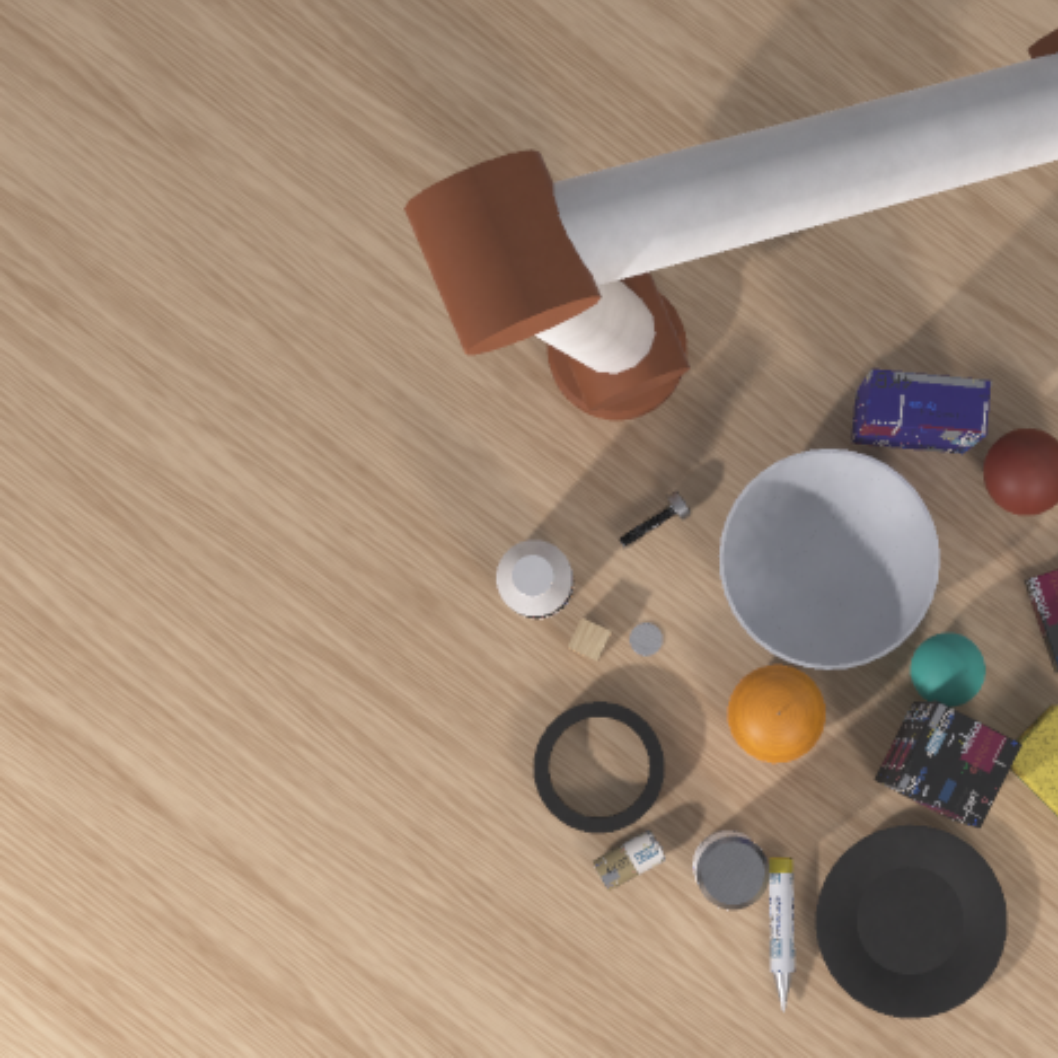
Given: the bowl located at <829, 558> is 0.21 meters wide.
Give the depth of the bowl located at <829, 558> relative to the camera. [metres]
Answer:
3.1 meters
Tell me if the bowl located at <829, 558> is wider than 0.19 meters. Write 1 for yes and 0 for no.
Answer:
1
